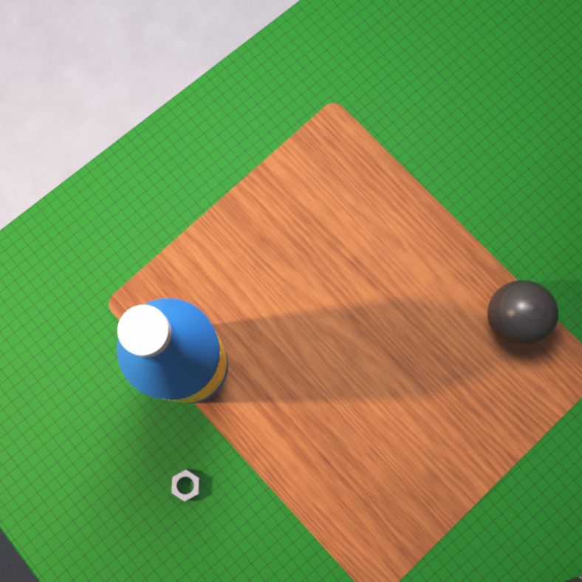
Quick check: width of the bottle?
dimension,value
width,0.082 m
0.082 m
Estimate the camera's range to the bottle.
About 0.476 m
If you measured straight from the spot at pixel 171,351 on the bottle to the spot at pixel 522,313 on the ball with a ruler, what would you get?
About 0.362 m
